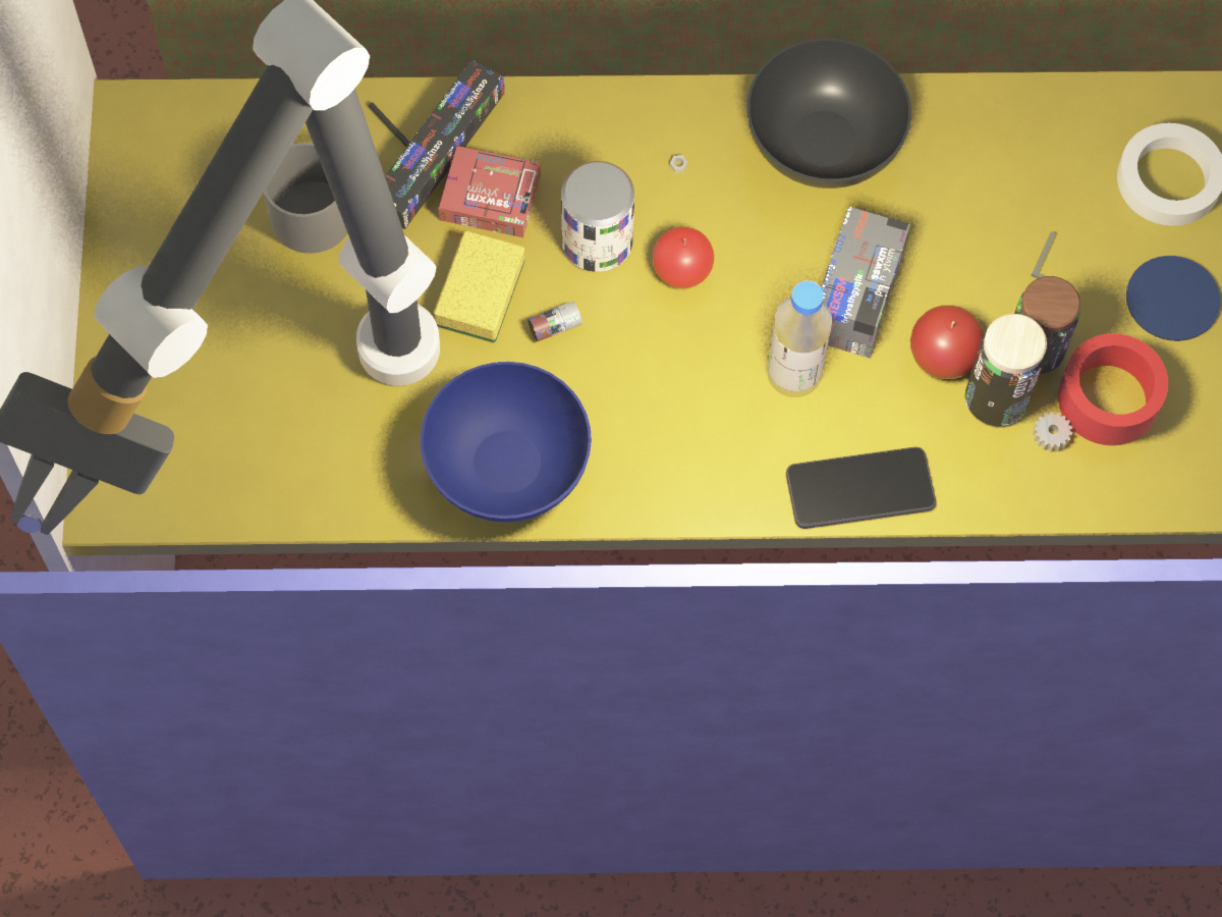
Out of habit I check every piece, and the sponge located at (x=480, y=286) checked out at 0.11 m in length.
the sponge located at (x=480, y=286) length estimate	0.11 m
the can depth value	2.77 m
